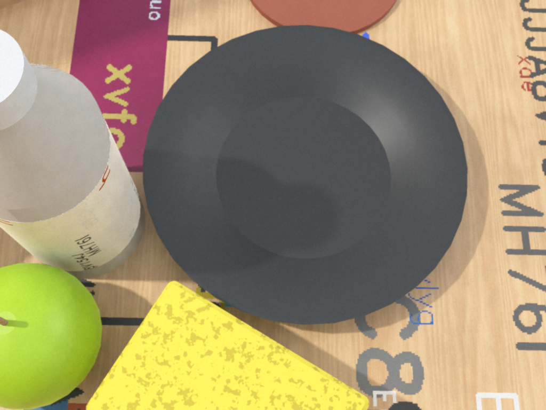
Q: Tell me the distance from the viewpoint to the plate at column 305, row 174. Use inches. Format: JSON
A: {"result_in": 13.3}
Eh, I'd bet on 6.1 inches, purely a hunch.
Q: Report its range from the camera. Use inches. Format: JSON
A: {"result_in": 13.3}
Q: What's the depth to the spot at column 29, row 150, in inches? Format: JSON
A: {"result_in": 8.5}
